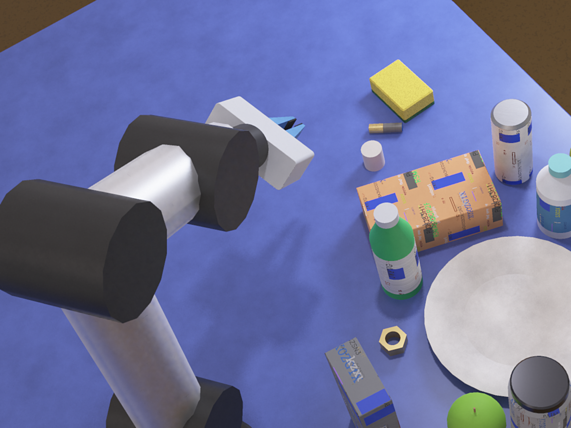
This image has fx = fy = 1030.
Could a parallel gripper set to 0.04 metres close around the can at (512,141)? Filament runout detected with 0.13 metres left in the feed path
no
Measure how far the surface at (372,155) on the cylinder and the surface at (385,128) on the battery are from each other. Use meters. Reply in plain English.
My estimate is 0.07 metres.
